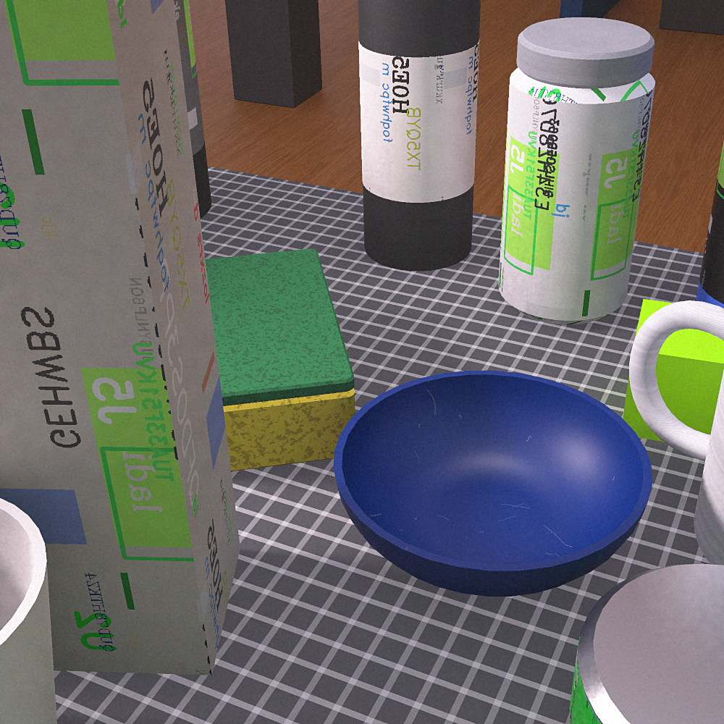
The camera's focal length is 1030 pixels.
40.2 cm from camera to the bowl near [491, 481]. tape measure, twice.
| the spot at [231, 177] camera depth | 66.6 cm |
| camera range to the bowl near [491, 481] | 40.2 cm |
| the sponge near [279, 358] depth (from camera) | 41.4 cm |
